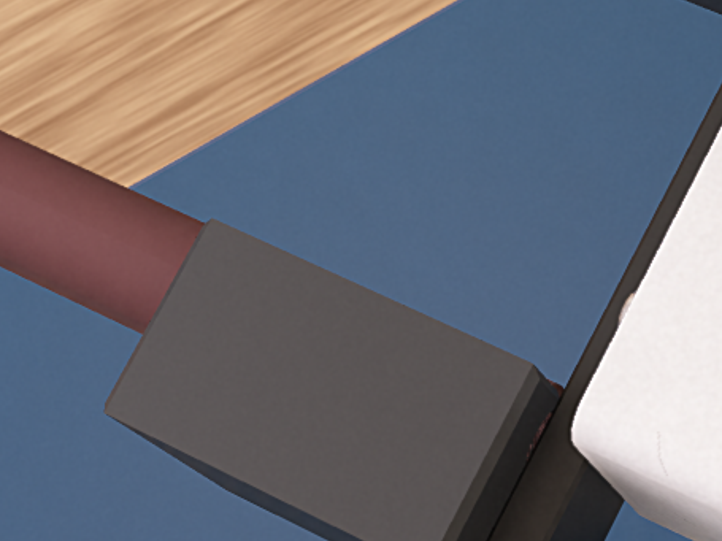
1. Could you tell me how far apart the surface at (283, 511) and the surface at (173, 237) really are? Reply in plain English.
Looks like 3.2 cm.
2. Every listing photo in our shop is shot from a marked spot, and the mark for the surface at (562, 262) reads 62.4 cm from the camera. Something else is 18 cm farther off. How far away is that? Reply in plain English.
That comes to 80.4 cm.
